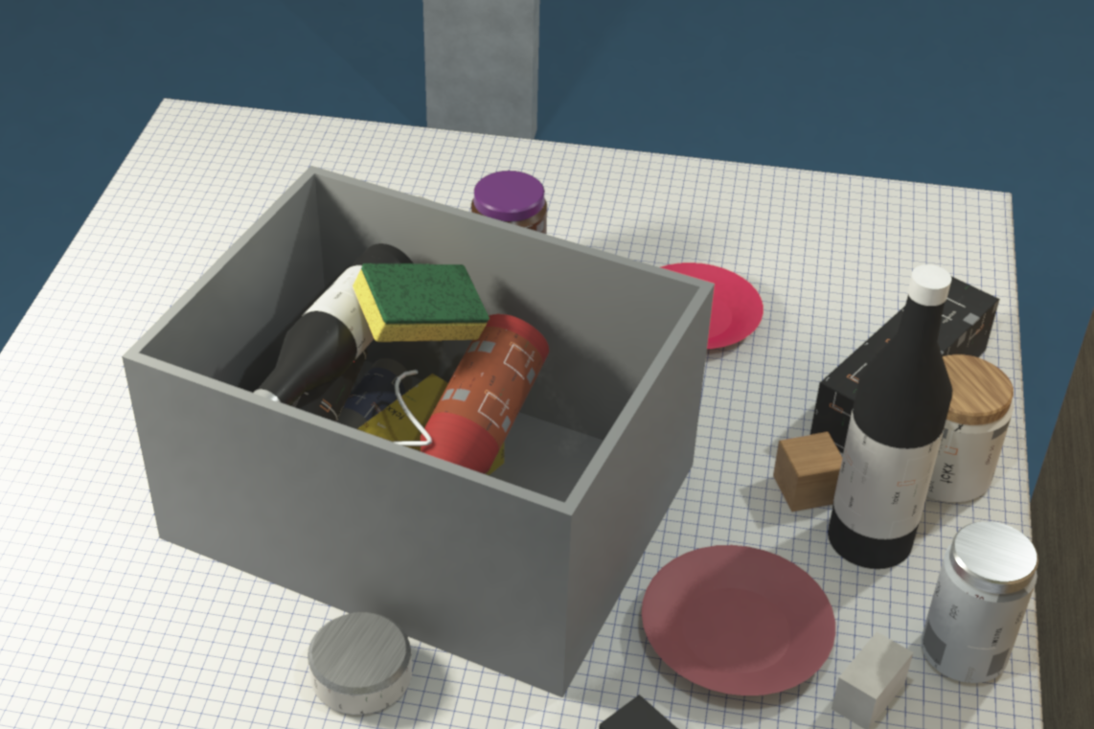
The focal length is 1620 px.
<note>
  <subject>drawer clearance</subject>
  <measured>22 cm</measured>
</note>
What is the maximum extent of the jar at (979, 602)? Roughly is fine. 14 cm
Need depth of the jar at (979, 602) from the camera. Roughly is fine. 127 cm
